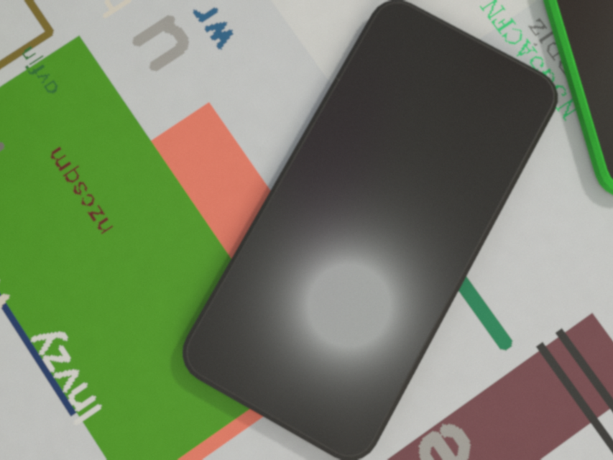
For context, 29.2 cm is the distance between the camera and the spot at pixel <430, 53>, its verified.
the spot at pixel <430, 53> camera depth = 29.2 cm.
